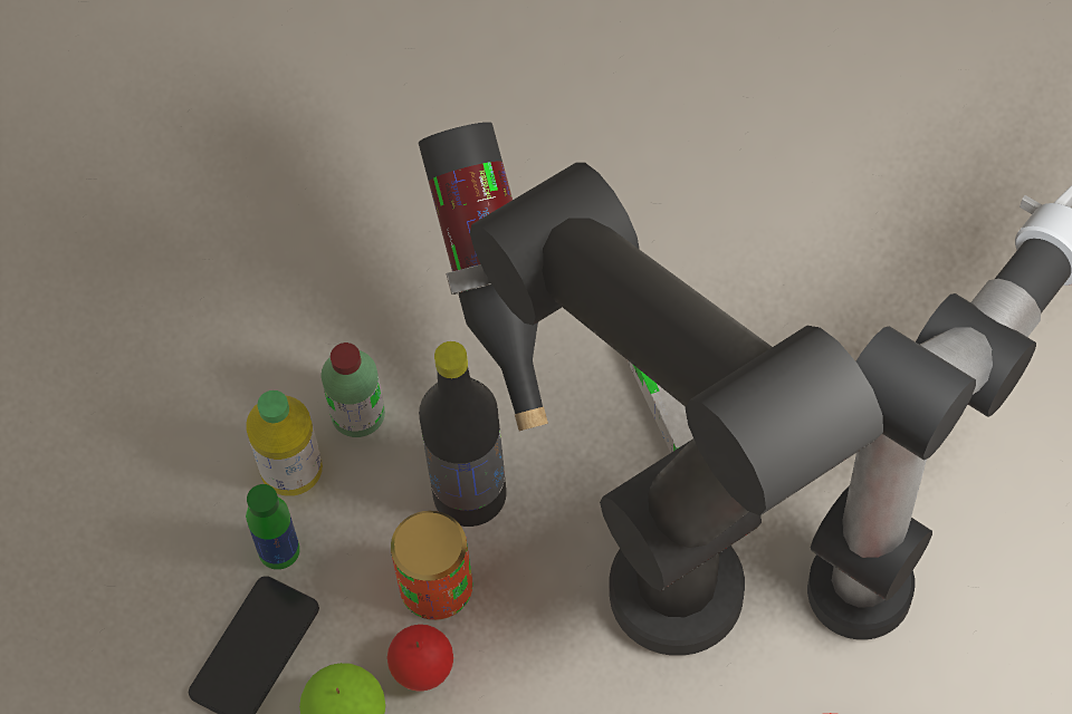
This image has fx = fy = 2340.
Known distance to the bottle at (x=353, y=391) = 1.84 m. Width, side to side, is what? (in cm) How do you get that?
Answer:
Distance from the camera ~ 184.0 cm, as given
Endpoints: (326, 396), (378, 383)
Span in pixels = sqrt((378 - 326)**2 + (396 - 383)**2) = 54 px
True span = distance from the camera * span in pixels / focal length = 184.0 * 54 / 2340 = 4.2 cm
